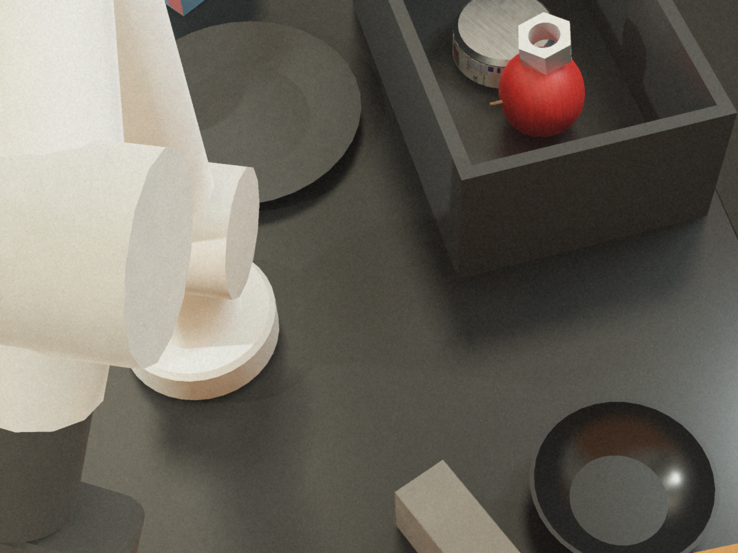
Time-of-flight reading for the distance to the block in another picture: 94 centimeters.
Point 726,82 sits 197.4 centimeters from the camera.
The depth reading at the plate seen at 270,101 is 110 centimeters.
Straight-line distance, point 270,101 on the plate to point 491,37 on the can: 18.8 centimeters.
